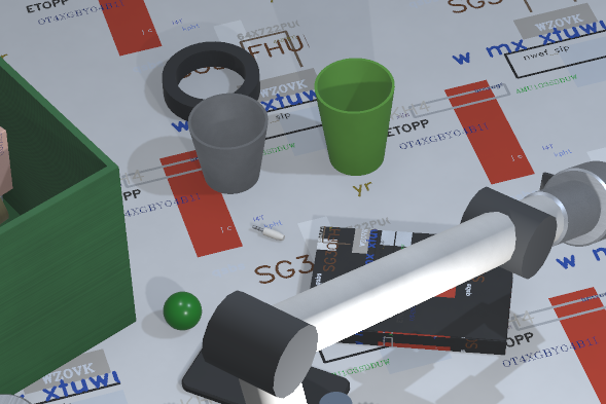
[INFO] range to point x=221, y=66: 312 cm
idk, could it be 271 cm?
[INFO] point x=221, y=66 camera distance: 312 cm
